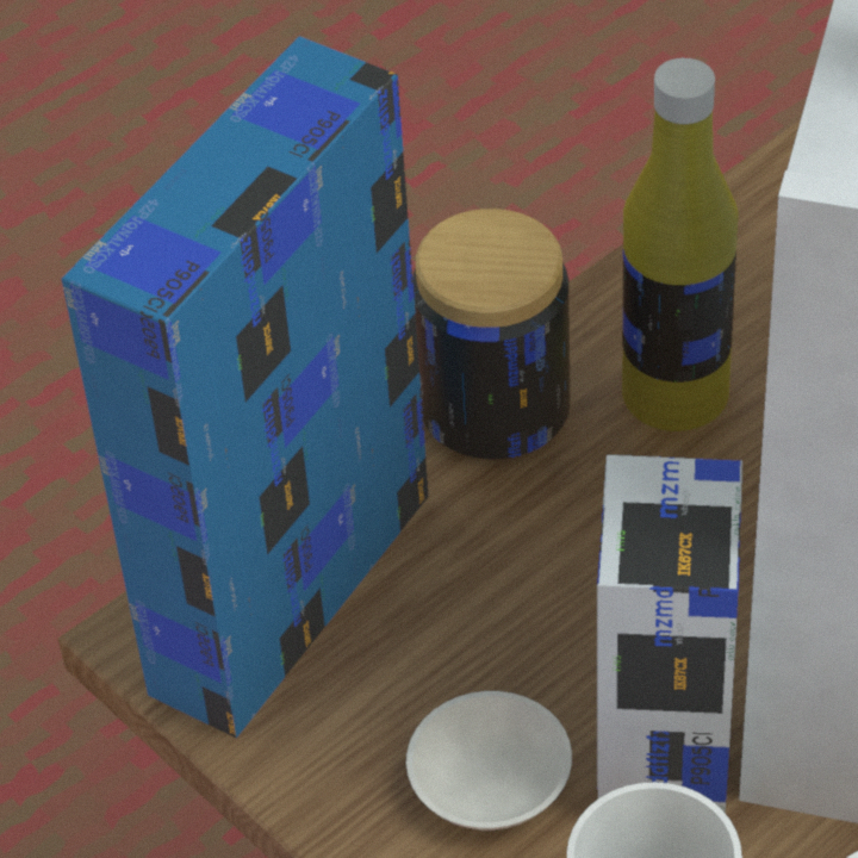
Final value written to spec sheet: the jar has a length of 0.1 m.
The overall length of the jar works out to 0.1 m.
